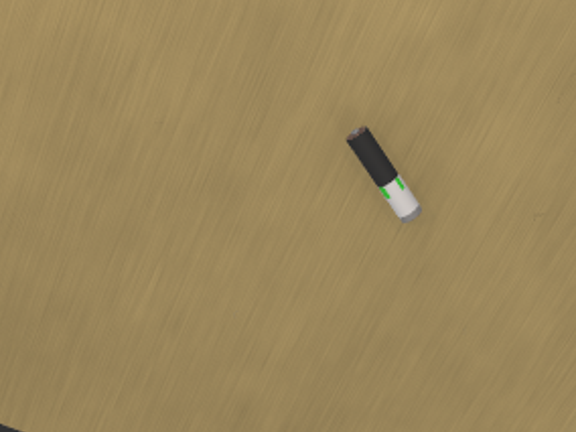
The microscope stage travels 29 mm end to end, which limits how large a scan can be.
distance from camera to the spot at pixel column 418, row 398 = 411 mm
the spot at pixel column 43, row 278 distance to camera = 409 mm
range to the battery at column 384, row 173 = 360 mm
